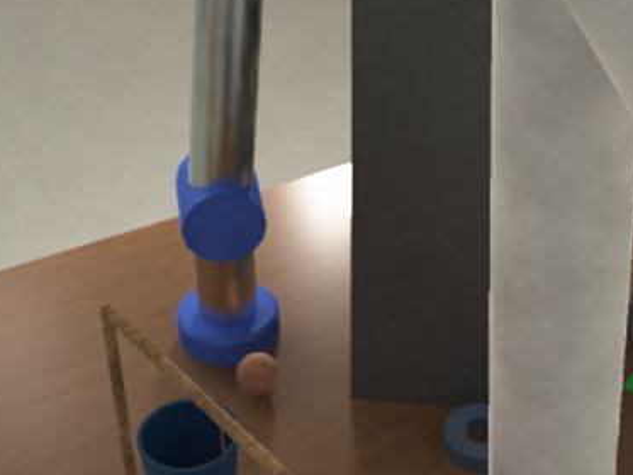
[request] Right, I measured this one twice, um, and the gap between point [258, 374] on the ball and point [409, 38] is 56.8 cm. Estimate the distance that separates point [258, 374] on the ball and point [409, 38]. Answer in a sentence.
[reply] I get 56.8 cm.
